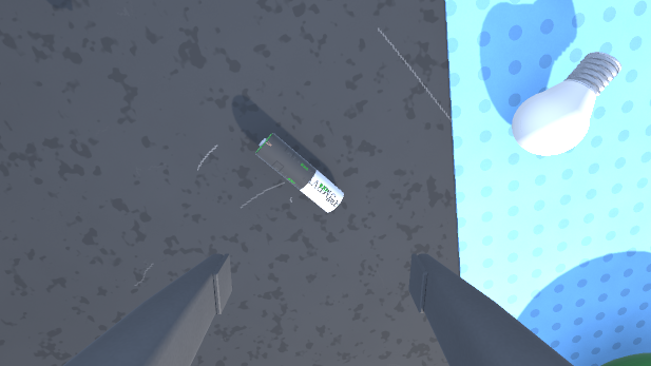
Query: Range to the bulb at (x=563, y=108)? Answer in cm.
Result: 14.4
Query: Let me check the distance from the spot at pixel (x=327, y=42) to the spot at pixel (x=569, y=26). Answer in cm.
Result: 12.6
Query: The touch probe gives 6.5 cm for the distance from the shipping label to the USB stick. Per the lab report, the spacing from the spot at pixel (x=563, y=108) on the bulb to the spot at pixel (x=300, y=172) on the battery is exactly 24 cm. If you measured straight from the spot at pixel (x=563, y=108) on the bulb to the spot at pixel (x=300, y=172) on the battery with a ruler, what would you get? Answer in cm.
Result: 24
